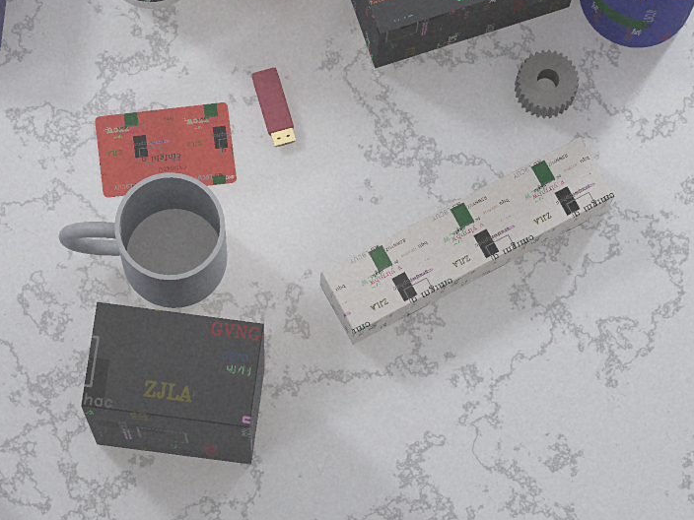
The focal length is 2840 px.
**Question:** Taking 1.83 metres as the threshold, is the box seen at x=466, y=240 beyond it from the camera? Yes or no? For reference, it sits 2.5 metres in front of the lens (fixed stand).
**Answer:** yes

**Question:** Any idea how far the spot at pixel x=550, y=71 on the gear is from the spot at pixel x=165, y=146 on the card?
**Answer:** 0.35 metres

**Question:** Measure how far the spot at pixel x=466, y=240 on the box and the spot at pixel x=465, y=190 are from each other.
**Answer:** 0.08 metres

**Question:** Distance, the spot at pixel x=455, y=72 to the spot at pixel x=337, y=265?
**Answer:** 0.23 metres

